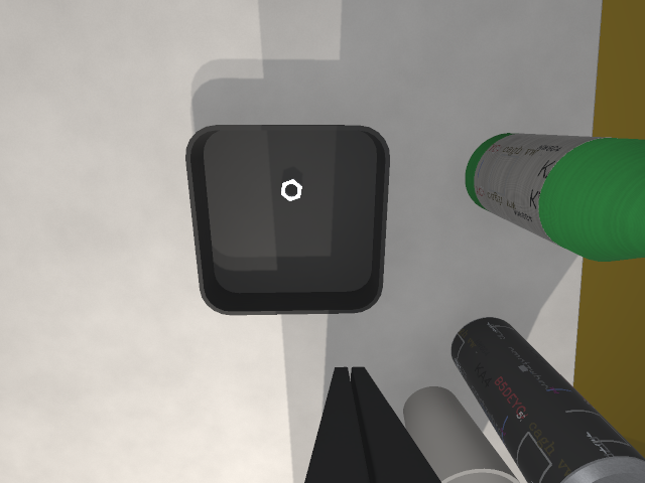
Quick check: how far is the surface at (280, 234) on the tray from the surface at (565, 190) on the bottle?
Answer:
0.168 metres
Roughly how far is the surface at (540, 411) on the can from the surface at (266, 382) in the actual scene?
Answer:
0.193 metres
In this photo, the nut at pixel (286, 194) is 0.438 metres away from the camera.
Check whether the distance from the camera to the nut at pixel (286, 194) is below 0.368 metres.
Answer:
no
